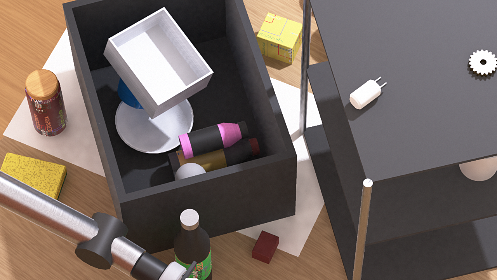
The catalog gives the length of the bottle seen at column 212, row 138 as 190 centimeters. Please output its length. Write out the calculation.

190 centimeters can't be right, so I'll go by the picture.
Distance ≈ 293.0 cm
Opposite edges: (181, 147), (247, 128)
Size in pixels = √((247 − 181)² + (147 − 128)²) = 69 px
Focal length ≈ 1690 px
Physical size = distance × size in pixels / focal length = 293.0 × 69 / 1690 = 12.0 cm
